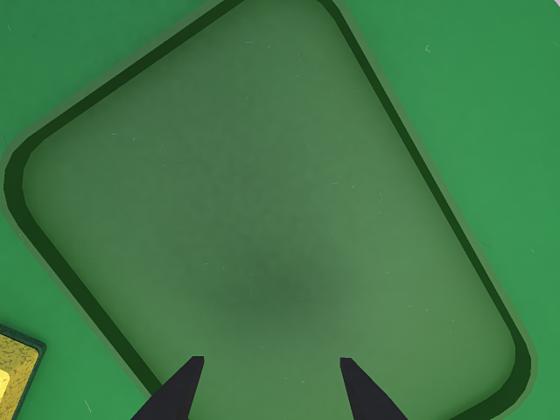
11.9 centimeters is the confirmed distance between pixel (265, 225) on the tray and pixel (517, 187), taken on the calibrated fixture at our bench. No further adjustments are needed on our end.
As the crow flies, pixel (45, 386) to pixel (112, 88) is 15.1 centimeters.
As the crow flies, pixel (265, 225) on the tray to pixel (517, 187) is 11.9 centimeters.
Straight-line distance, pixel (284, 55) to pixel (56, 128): 10.3 centimeters.
